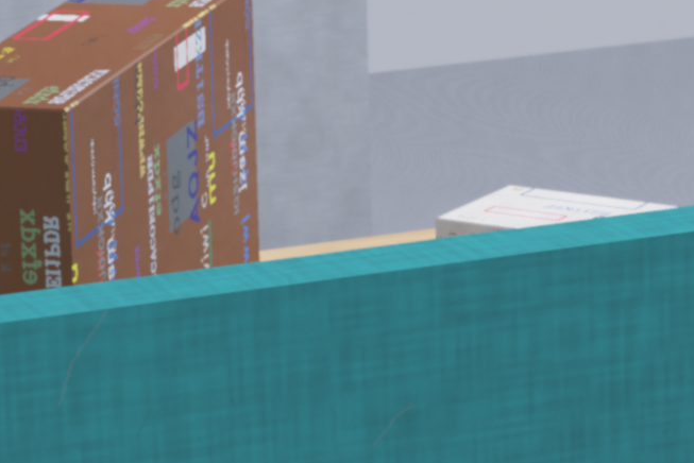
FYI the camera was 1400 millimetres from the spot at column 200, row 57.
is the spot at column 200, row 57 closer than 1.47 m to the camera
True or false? true
